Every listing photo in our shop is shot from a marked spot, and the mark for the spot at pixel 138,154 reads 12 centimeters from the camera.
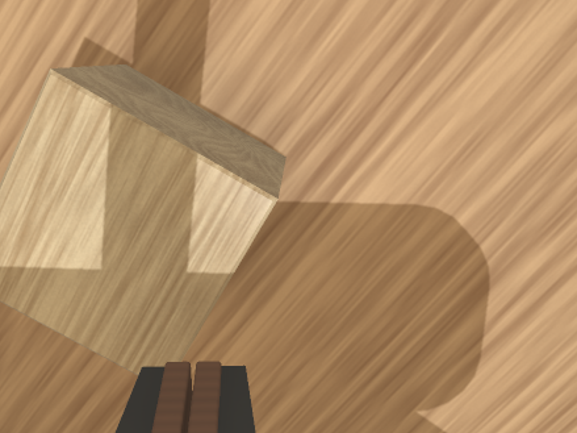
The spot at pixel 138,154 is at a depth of 12 centimeters.
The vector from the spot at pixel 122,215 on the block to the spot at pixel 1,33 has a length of 8 centimeters.
